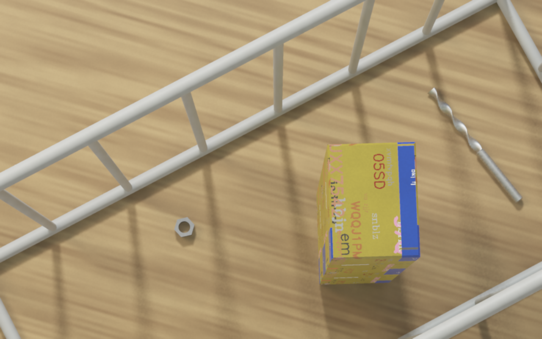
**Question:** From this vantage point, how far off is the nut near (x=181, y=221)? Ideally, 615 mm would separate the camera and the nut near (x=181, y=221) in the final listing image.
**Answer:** 895 mm

